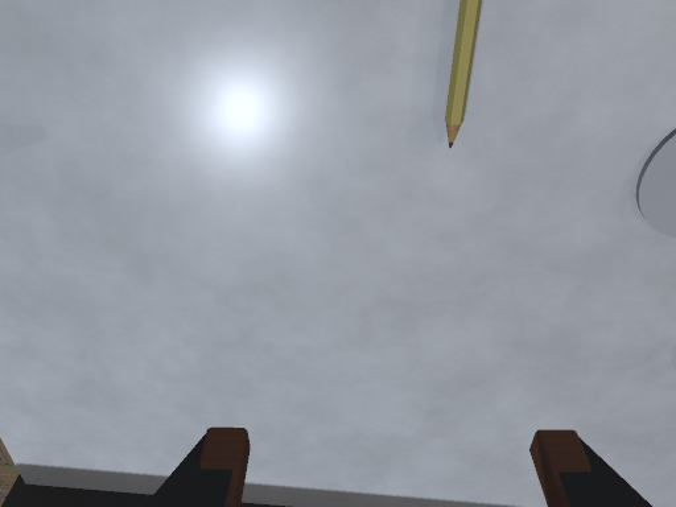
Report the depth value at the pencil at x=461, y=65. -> Close to 0.256 m.
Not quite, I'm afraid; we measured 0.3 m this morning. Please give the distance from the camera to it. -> The camera is 0.3 m from the pencil at x=461, y=65.
